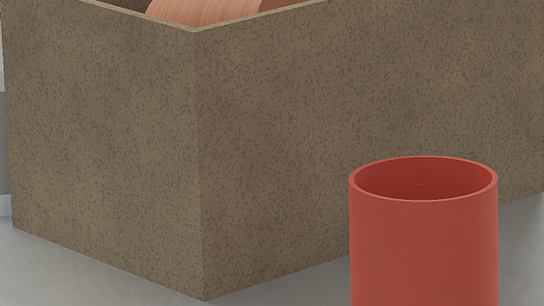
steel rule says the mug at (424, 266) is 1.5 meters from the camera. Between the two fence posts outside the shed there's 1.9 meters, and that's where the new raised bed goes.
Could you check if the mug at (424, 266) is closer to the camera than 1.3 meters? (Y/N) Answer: N.
